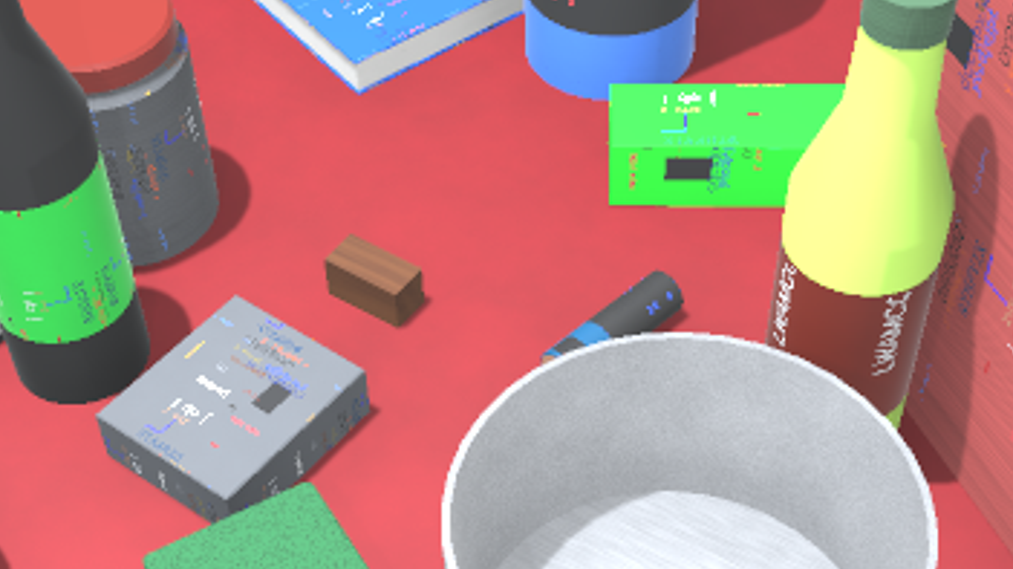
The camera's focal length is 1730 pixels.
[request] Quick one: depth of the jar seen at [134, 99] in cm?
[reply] 73 centimetres
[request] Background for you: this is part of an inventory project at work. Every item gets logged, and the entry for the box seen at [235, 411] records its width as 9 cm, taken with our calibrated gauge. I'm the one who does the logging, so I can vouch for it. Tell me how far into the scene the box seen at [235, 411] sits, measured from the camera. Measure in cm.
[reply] 70.8 centimetres
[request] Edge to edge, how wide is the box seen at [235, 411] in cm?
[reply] 9 centimetres
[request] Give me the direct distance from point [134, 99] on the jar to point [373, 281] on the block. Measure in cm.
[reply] 12.7 centimetres
